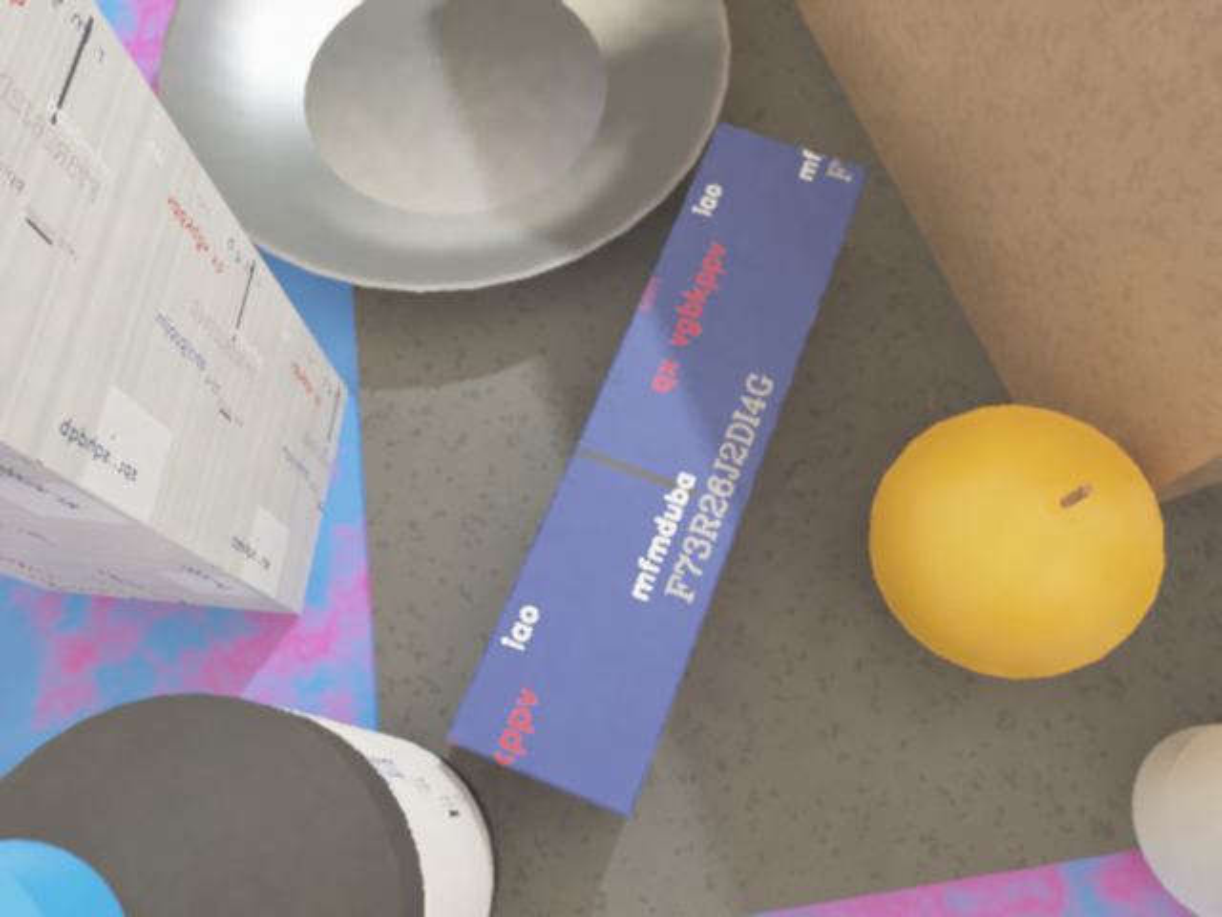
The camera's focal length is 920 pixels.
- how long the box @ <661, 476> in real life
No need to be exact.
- It's about 18 centimeters long.
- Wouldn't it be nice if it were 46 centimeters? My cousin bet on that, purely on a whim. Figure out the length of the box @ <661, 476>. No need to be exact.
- Estimated 18 centimeters.
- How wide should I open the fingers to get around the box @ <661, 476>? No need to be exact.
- Just about 4 centimeters.
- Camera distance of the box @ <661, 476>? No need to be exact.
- Looks like 23 centimeters.
